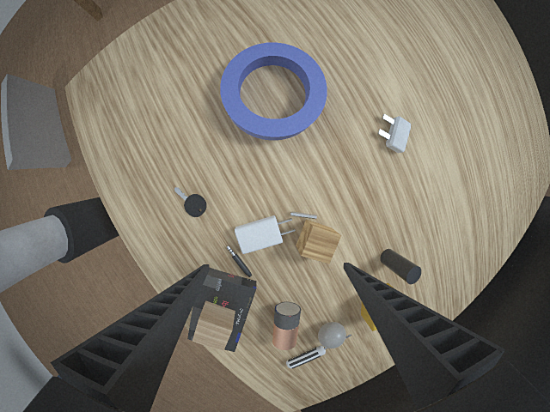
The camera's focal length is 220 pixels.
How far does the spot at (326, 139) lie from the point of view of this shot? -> Approx. 23.9 centimetres.
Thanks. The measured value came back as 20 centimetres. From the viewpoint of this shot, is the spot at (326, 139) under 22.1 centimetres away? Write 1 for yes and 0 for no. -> 1
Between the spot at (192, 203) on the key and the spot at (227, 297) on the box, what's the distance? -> Approx. 9.7 centimetres.
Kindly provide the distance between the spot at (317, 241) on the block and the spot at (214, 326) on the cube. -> Approx. 12 centimetres.
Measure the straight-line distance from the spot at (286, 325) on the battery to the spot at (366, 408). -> Approx. 33.5 centimetres.
